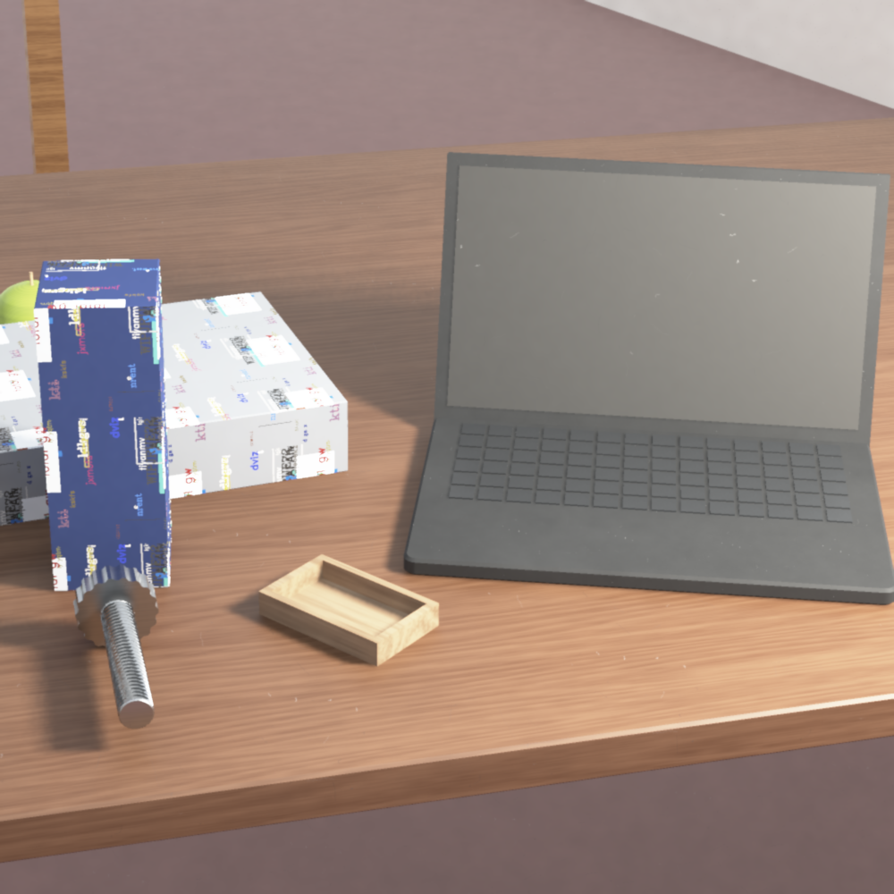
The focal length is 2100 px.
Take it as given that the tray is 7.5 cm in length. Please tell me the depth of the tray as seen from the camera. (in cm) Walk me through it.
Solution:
Actual size = 7.5 cm (as stated)
Endpoints: (277, 580), (418, 638)
Size in the image = √((418 − 277)² + (638 − 580)²) = 152 px
Depth = focal length × actual size / size in the image = 2100 × 7.5 / 152 = 103.6 cm
